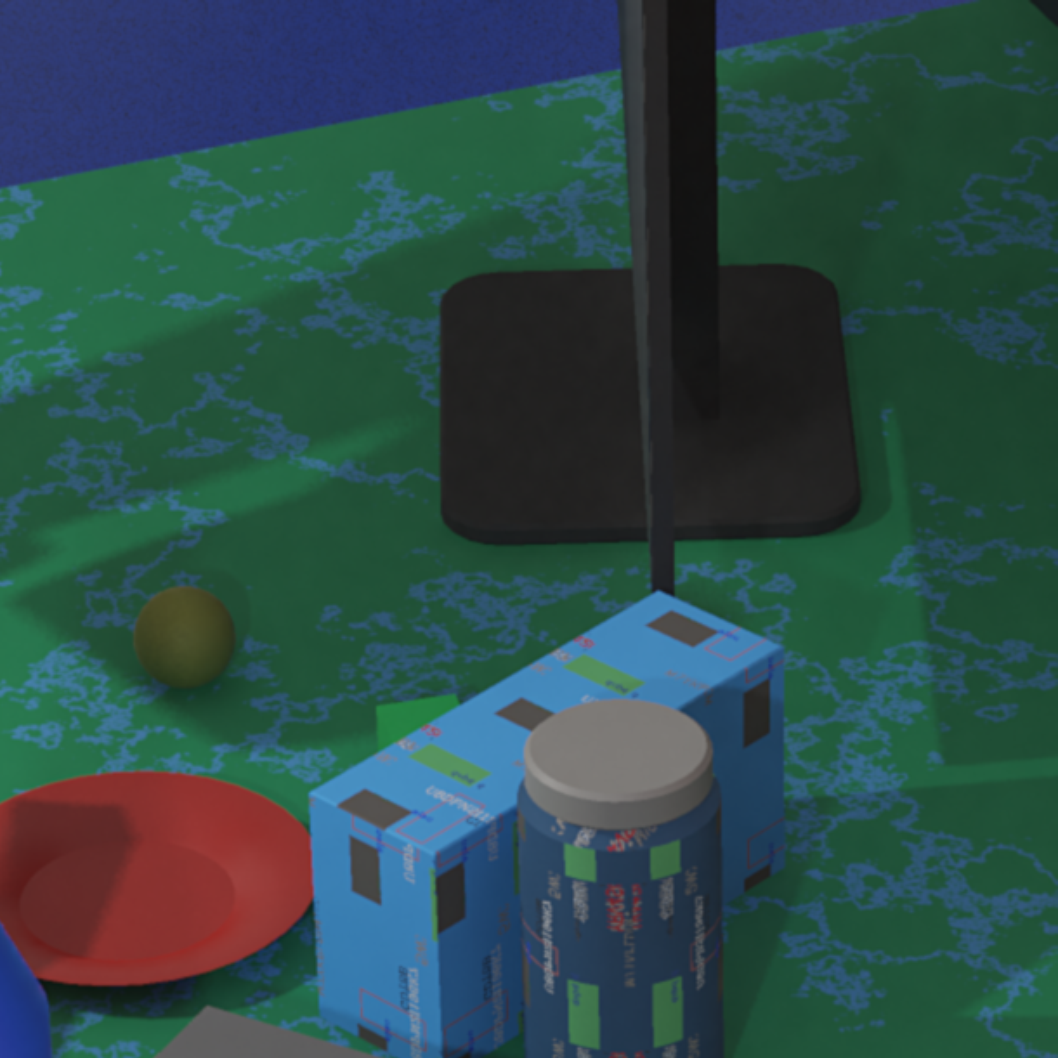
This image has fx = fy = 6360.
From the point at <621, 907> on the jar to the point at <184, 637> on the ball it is 0.34 m.
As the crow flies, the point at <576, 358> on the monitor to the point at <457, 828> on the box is 0.5 m.
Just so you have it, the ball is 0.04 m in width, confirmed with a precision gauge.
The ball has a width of 0.04 m.
